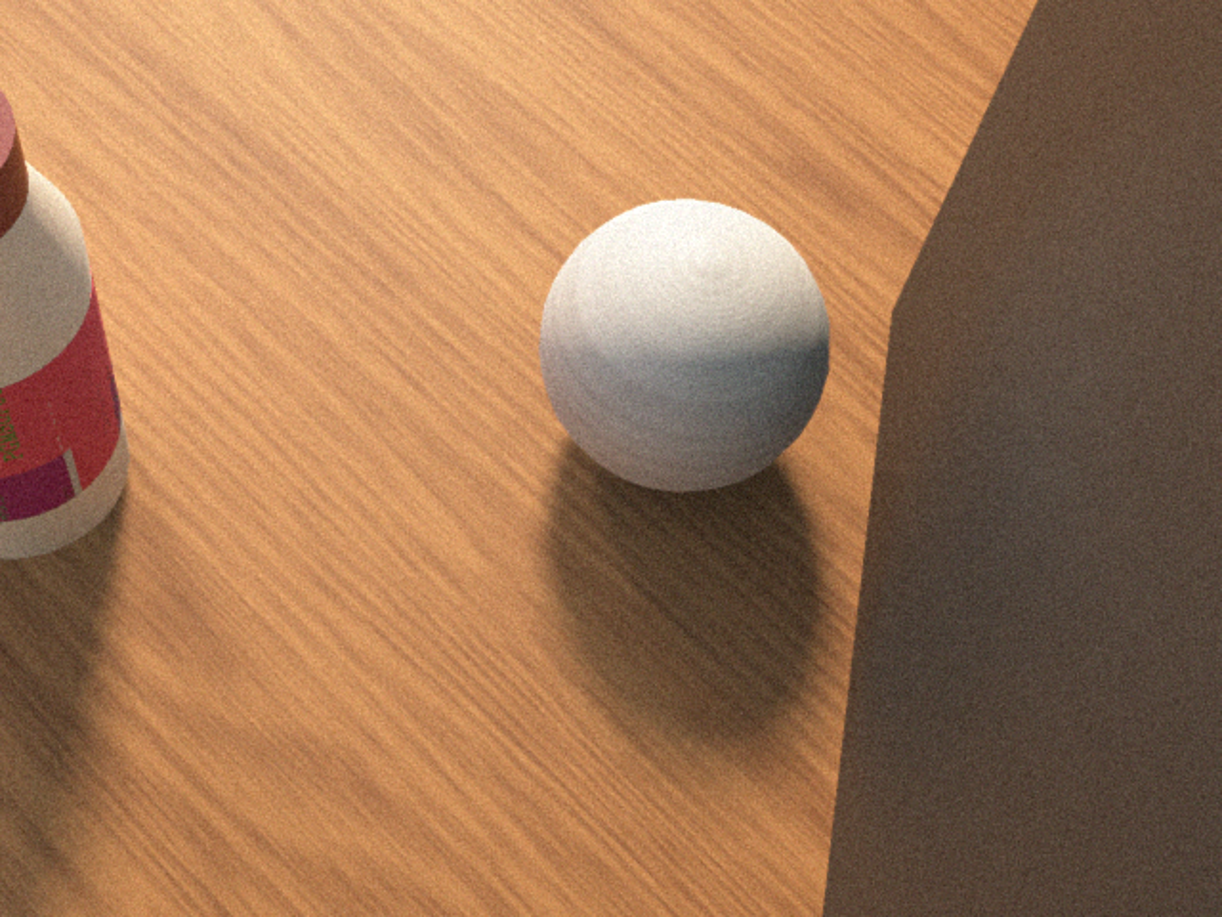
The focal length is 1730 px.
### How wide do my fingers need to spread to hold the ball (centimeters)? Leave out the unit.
5.5

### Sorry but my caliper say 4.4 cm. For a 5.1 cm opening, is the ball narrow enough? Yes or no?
yes

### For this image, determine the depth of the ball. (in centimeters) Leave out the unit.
24.8

